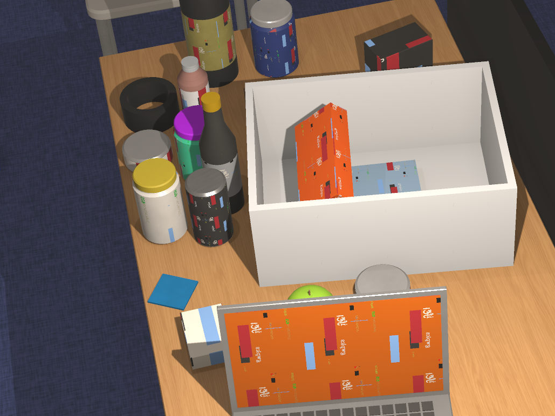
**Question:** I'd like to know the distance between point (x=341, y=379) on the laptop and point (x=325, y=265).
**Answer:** 0.8 feet

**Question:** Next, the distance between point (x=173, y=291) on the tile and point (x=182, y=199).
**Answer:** 0.5 feet

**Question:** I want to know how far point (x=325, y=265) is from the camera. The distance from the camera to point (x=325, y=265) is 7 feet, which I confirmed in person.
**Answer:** 7 feet

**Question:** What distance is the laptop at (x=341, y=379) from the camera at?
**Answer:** 6.4 feet

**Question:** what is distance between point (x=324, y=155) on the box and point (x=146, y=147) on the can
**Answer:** 1.2 feet

